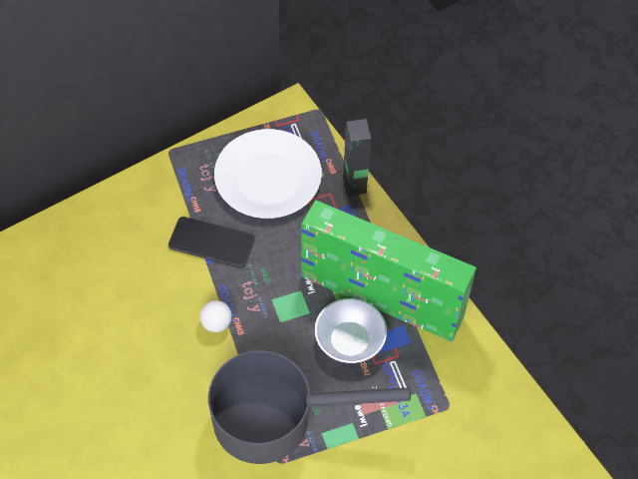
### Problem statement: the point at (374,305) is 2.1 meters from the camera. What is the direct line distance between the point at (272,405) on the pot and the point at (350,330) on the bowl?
0.19 meters

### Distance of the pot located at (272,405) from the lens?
2.01 meters

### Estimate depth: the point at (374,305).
2.1 meters

